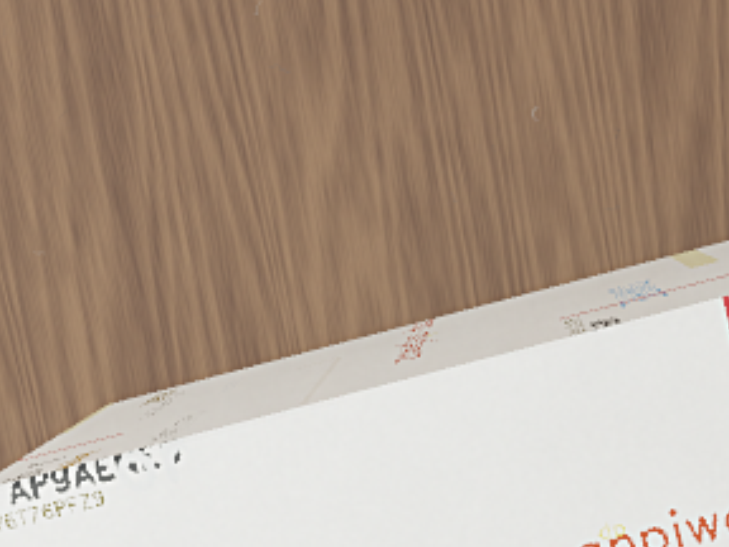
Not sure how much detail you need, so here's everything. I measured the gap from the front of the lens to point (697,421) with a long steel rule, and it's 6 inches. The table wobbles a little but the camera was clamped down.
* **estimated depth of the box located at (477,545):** 6 inches.
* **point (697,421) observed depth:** 6 inches.
